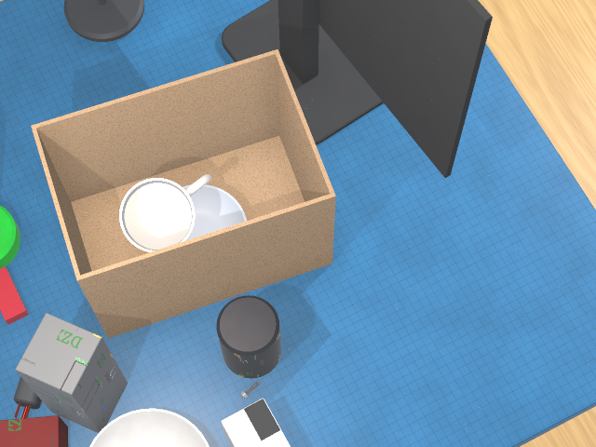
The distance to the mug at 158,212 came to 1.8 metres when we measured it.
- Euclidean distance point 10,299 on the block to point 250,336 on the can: 0.4 metres
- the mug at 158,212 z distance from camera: 1.8 metres
